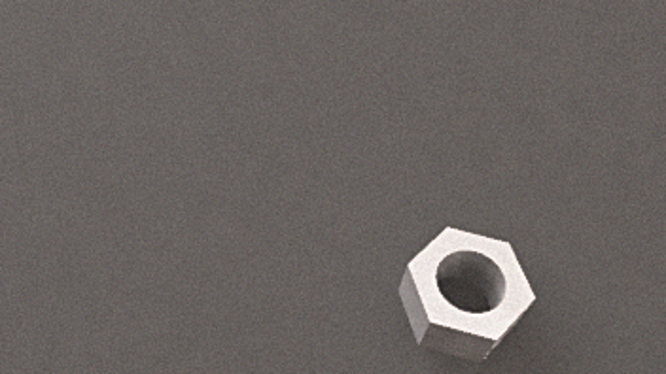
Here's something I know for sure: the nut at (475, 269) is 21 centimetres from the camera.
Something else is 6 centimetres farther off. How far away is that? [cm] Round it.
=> 27 centimetres
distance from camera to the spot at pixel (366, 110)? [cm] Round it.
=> approximately 25 centimetres
